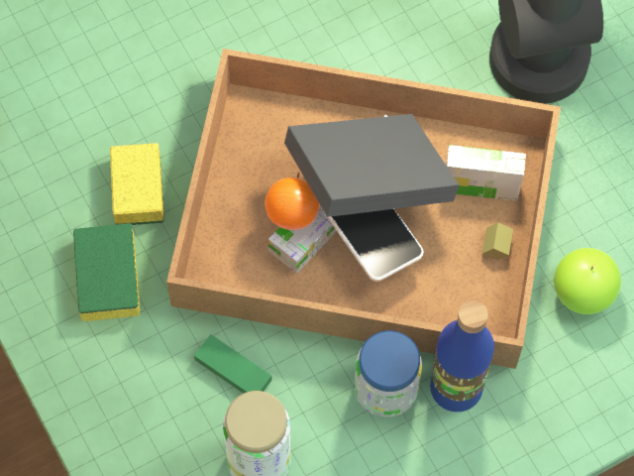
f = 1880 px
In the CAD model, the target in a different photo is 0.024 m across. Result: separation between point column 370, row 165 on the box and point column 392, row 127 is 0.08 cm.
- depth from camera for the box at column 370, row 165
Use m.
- 2.1 m
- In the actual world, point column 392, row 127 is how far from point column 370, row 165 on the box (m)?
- 0.08 cm can't be right. It looks like about 0.08 m.
